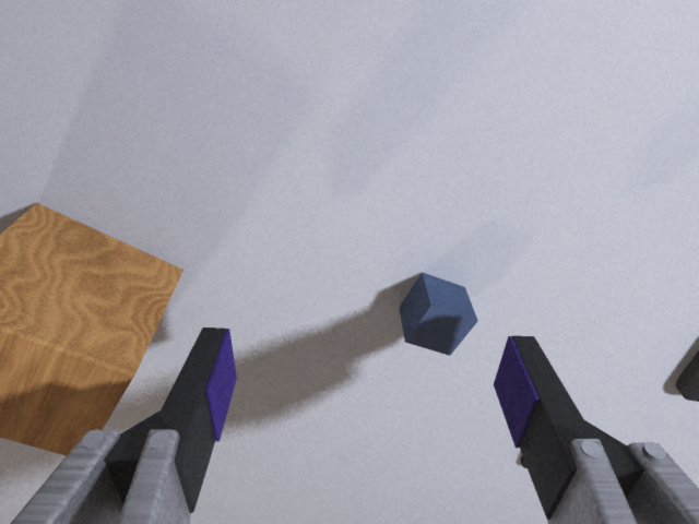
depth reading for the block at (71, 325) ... 12.8 cm
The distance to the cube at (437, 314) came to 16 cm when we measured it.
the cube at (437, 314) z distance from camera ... 16 cm
